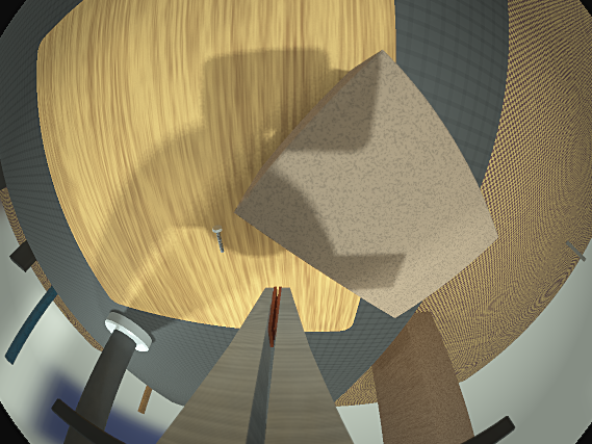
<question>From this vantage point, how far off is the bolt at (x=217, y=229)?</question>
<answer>It's 0.149m away.</answer>
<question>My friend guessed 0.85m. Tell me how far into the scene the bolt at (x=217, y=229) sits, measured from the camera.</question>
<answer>Around 0.149m.</answer>
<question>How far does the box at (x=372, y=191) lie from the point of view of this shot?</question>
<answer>Its depth is about 0.075m.</answer>
